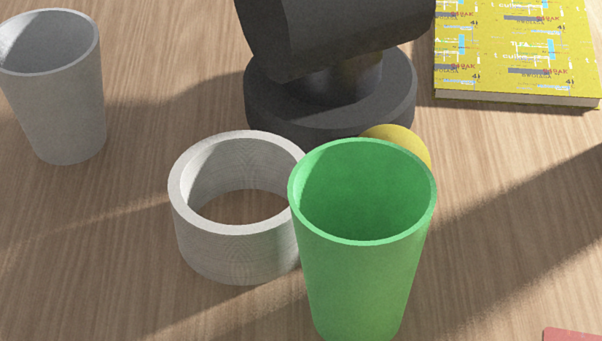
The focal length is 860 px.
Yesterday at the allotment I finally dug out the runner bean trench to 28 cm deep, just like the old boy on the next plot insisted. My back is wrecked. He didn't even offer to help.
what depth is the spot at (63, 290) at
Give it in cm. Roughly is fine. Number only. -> 54
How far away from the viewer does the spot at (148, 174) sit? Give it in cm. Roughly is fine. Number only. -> 61
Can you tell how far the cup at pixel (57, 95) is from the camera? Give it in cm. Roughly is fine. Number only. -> 56
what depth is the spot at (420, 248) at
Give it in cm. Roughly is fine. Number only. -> 45
